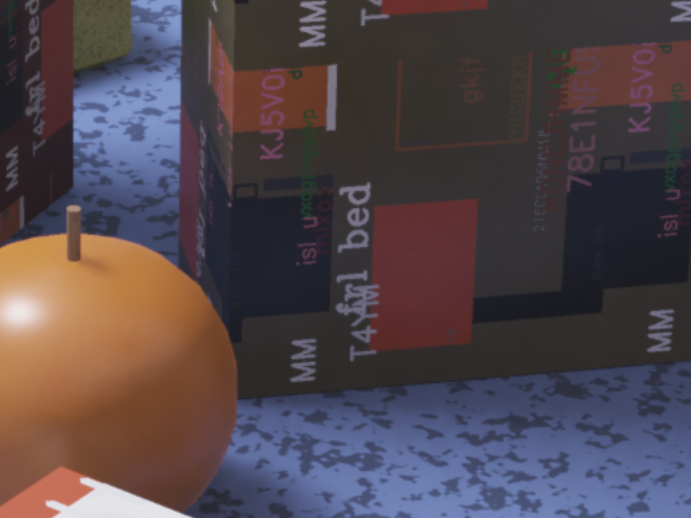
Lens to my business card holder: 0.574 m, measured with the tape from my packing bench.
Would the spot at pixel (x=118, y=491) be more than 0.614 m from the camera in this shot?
Yes
